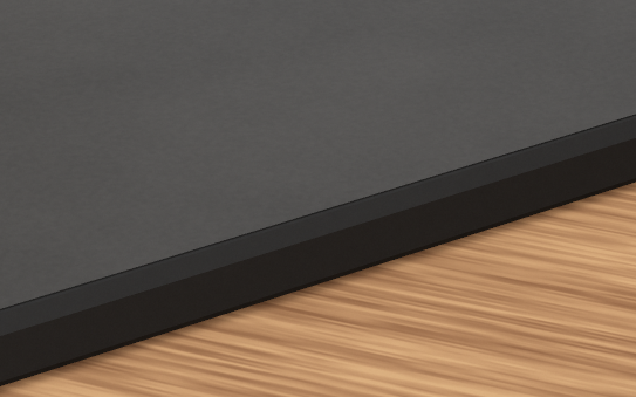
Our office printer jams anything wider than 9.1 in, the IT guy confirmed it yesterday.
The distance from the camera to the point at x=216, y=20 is 12.8 in.
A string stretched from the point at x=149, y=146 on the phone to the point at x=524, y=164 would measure 1.6 in.
